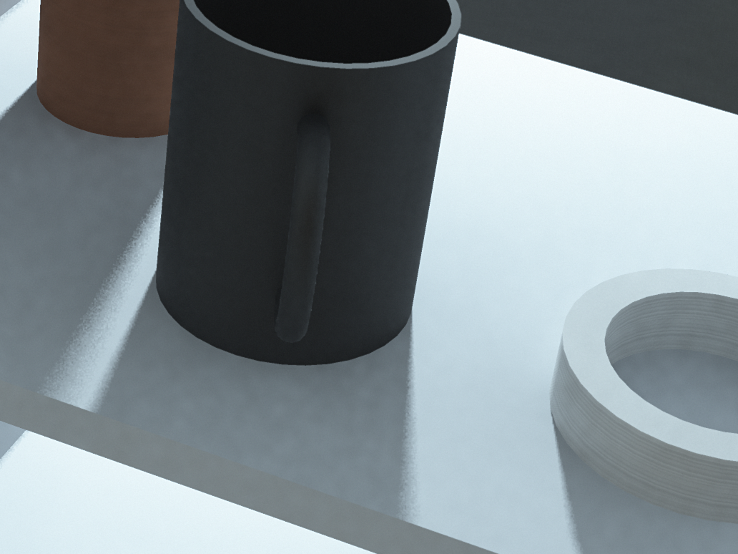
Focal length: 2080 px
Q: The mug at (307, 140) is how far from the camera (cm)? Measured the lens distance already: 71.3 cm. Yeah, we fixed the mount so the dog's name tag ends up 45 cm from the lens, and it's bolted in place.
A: 71.3 cm
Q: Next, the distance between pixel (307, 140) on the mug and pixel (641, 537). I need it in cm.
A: roughly 18.3 cm
